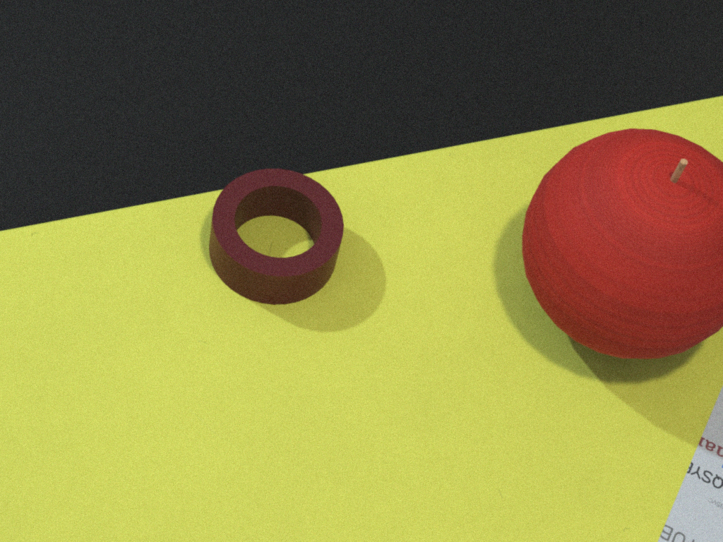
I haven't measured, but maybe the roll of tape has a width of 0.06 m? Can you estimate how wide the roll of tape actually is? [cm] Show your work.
Distance from the camera ≈ 51.1 cm
Opposite edges: (211, 228), (339, 244)
Apparent size = sqrt((339 - 211)^2 + (244 - 228)^2) = 129 px
Focal length ≈ 1410 px
Real size = distance from the camera * apparent size / focal length = 51.1 * 129 / 1410 = 4.7 cm
